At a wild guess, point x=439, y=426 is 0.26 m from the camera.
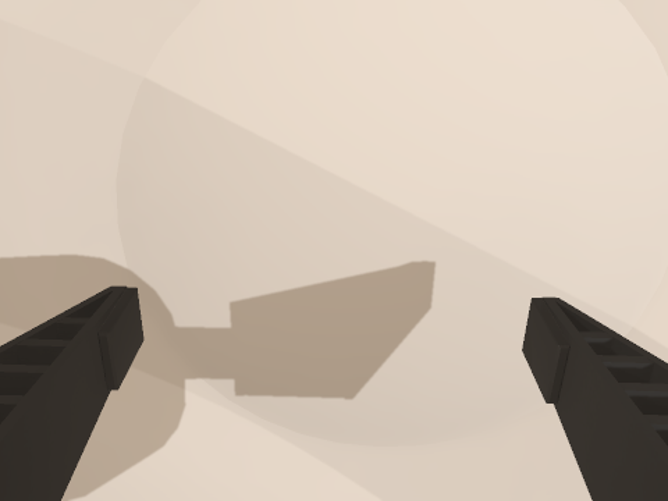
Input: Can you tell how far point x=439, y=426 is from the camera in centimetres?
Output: 19.1
